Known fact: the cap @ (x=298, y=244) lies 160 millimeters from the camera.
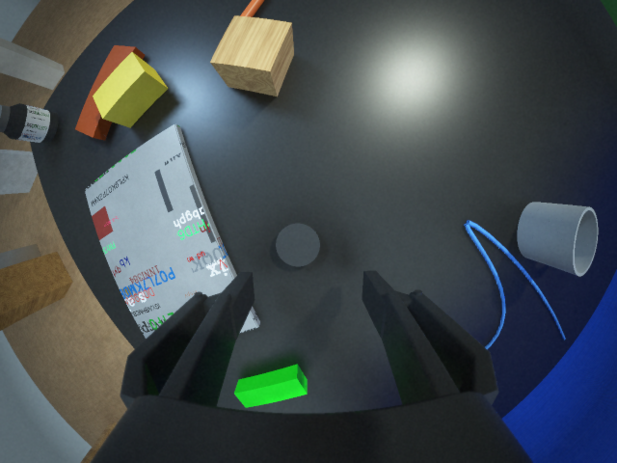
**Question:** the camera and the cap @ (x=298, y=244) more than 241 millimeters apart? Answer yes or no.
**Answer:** no

